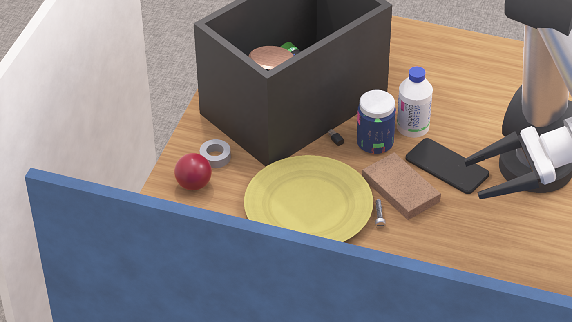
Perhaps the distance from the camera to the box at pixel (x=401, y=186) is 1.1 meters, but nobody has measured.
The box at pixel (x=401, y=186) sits 2.51 meters from the camera.
